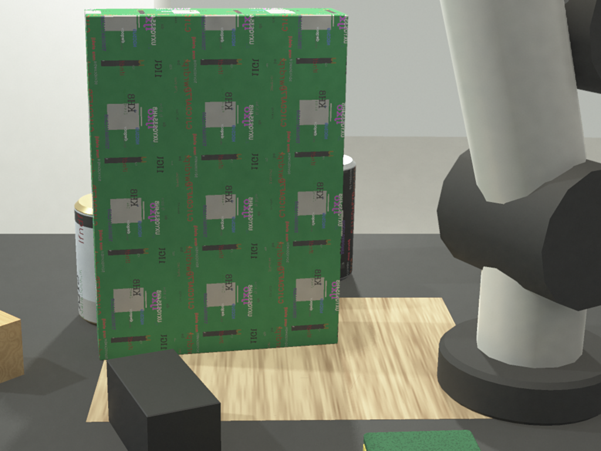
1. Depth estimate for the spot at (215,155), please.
850 millimetres
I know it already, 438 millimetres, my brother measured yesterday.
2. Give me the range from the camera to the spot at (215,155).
438 millimetres
